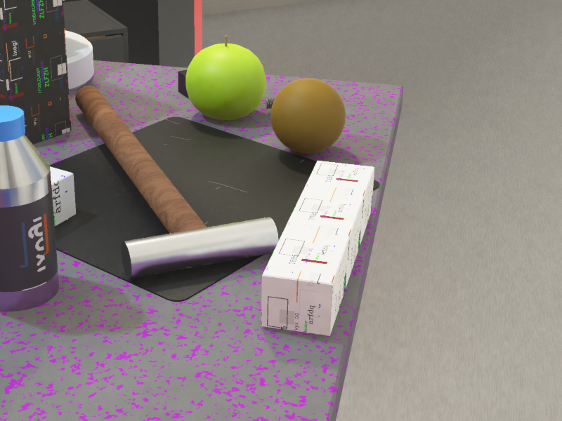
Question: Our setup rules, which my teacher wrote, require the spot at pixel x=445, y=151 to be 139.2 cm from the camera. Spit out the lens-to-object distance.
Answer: roughly 300.7 cm

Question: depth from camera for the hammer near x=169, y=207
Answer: roughly 80.6 cm

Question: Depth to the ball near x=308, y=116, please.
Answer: roughly 92.2 cm

